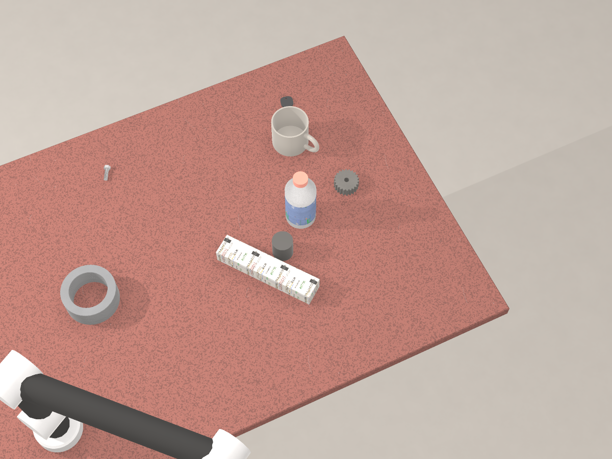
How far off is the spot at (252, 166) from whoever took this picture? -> Around 2.09 meters
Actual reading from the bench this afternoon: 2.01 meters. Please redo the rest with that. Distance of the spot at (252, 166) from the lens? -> 2.01 meters
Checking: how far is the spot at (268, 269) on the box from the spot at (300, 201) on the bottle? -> Around 0.15 meters
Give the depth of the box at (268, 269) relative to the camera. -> Around 1.86 meters
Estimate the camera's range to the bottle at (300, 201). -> Around 1.85 meters
